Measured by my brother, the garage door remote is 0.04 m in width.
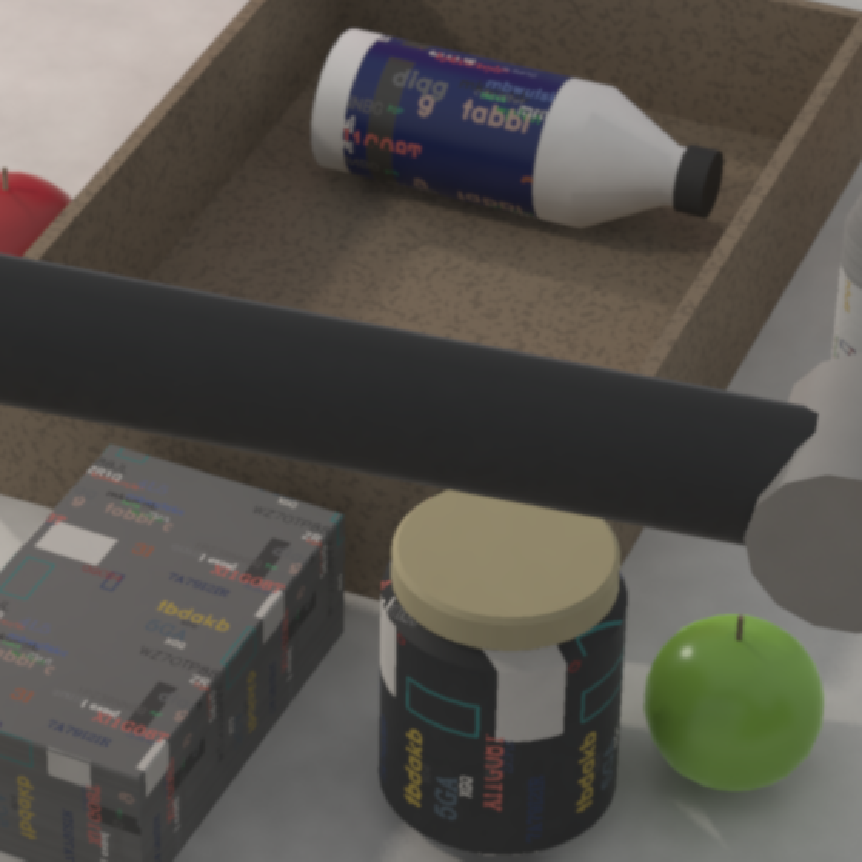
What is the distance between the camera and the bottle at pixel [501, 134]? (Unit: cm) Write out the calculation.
True size ~ 6.2 cm
Edges: (502, 208), (534, 69)
Size in the image = sqrt((534 - 502)**2 + (208 - 69)**2) = 143 px
Focal length ~ 3850 px
Depth = focal length * true size / size in the image = 3850 * 6.2 / 143 = 166.9 cm
